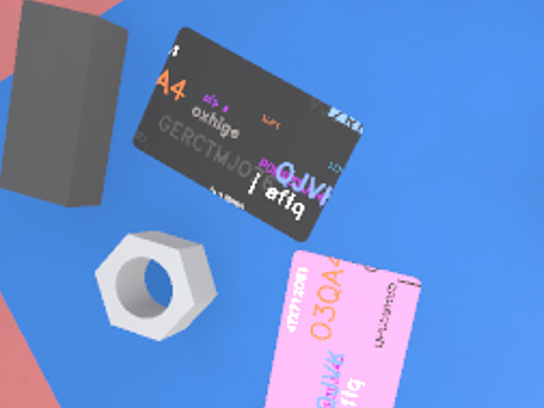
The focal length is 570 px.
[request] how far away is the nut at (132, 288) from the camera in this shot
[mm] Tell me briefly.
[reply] About 254 mm from the camera.
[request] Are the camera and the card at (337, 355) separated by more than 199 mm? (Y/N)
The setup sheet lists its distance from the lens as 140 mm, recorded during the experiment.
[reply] N.
